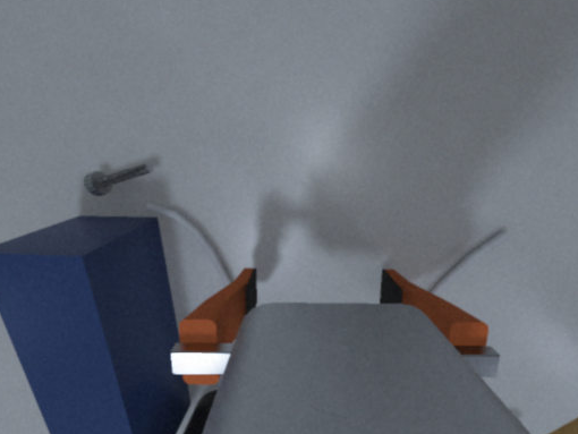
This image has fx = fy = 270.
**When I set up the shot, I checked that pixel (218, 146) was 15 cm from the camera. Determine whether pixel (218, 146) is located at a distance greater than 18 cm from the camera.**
nope

